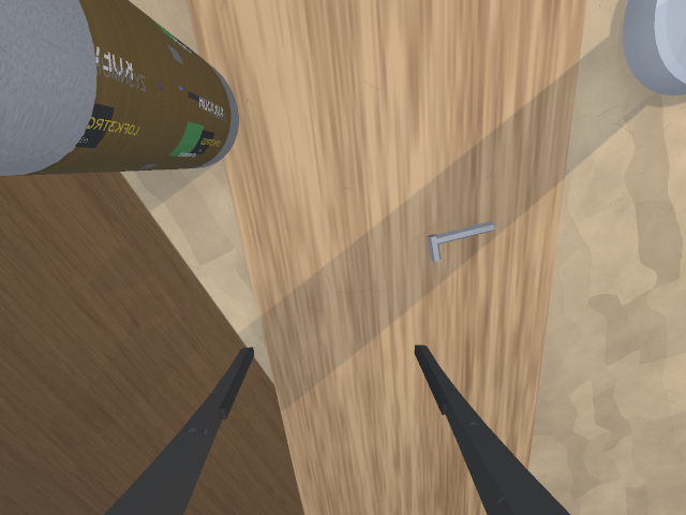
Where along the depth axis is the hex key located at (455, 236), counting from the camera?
Around 20.2 cm.
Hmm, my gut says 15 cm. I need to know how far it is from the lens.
About 20.2 cm.
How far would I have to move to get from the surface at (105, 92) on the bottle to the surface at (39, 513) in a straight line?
Roughly 271.9 cm in a straight line.
